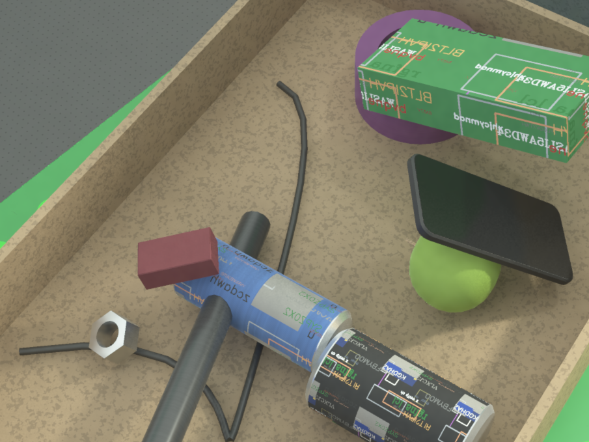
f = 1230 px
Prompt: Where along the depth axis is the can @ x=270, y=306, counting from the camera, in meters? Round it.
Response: Maybe 0.9 m.

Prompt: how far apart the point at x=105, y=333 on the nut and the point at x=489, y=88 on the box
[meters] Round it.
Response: 0.34 m or so.

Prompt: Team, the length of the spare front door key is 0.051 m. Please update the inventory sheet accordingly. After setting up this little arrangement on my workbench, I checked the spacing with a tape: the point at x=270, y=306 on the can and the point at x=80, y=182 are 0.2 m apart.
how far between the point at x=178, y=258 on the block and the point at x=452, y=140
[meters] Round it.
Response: 0.31 m

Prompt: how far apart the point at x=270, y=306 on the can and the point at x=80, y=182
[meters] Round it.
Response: 0.2 m

